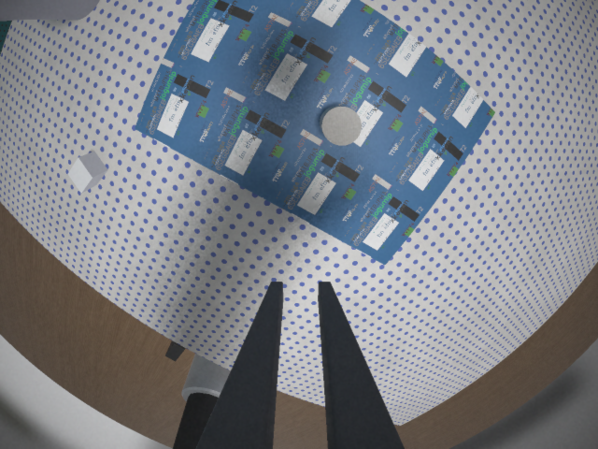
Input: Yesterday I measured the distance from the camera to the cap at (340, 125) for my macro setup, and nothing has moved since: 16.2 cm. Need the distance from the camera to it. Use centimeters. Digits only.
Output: 16.2
